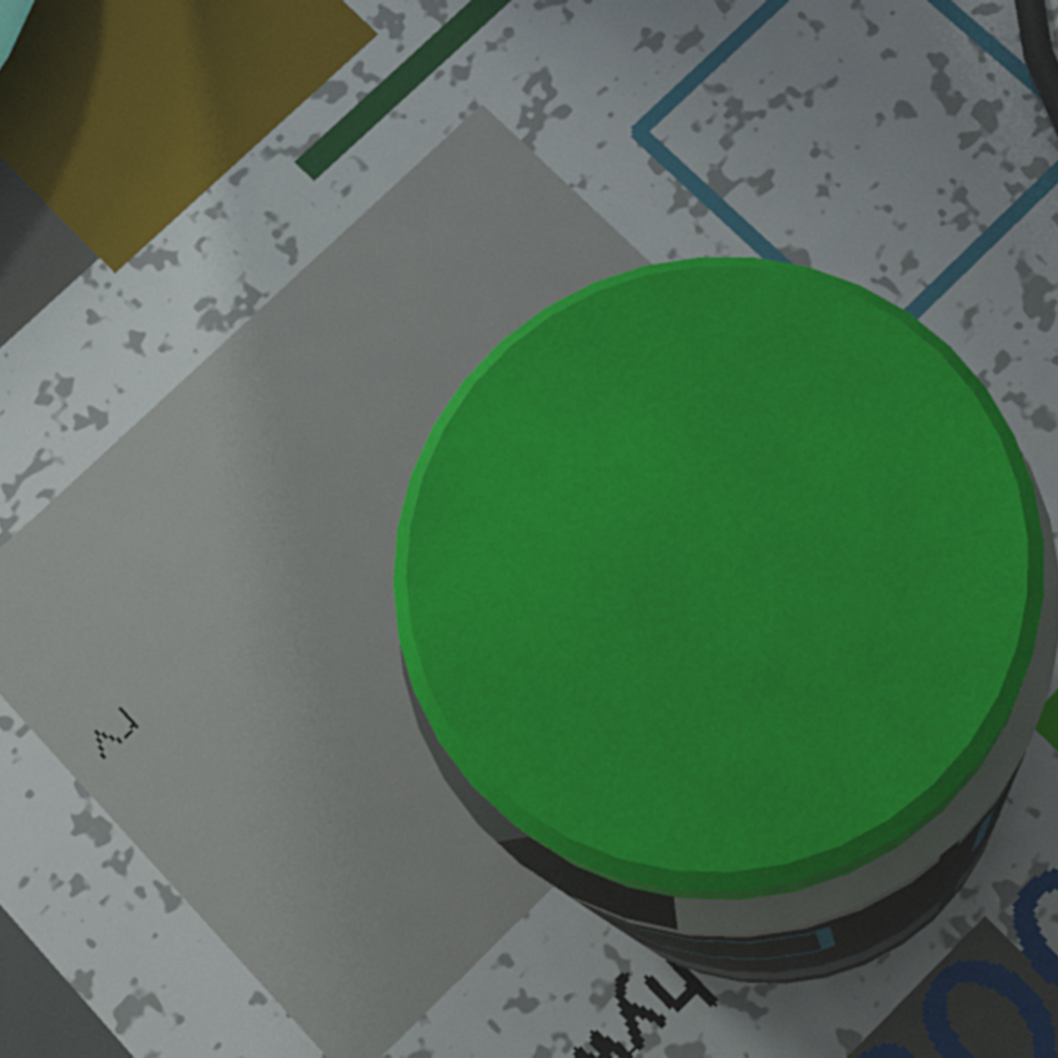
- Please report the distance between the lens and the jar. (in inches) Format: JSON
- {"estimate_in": 10.2}
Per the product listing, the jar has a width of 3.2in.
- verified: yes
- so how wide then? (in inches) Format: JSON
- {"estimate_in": 3.2}
